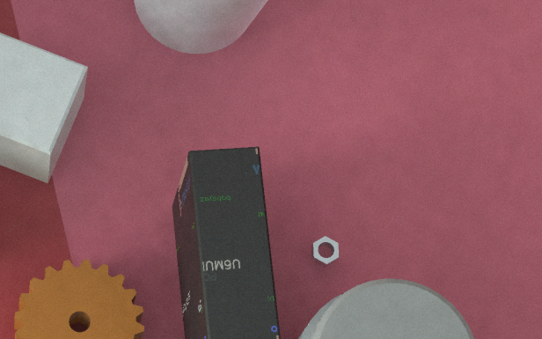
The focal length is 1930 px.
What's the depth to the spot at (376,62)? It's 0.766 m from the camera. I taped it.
0.766 m

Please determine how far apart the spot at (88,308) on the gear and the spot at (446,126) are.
0.163 m

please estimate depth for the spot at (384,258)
0.741 m

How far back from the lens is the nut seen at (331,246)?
0.736 m

